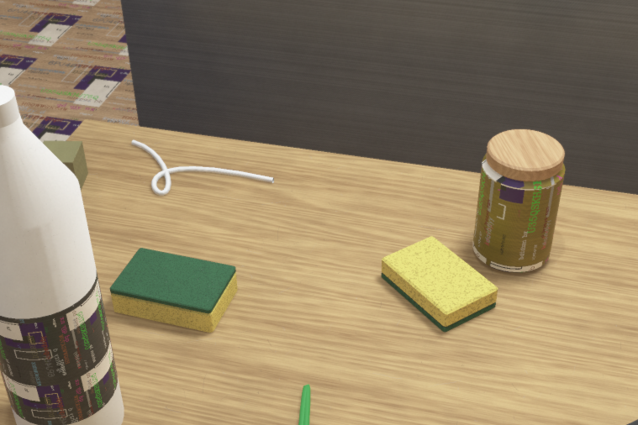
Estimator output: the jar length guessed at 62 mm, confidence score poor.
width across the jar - 75 mm.
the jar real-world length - 141 mm.
